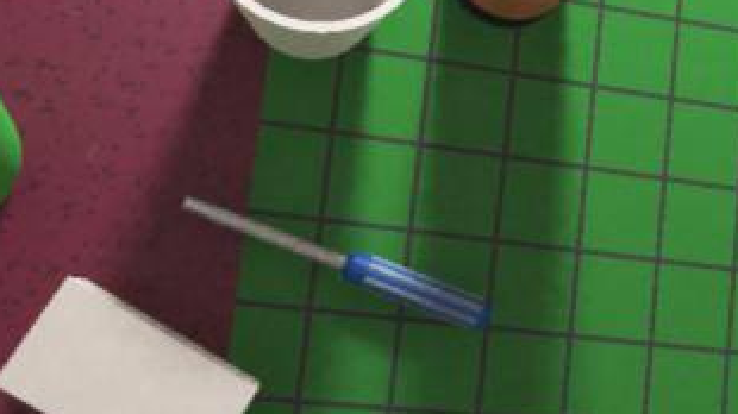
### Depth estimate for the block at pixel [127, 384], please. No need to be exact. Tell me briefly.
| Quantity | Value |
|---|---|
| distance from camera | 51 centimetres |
It's 51 centimetres away.

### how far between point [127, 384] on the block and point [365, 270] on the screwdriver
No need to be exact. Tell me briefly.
13 centimetres

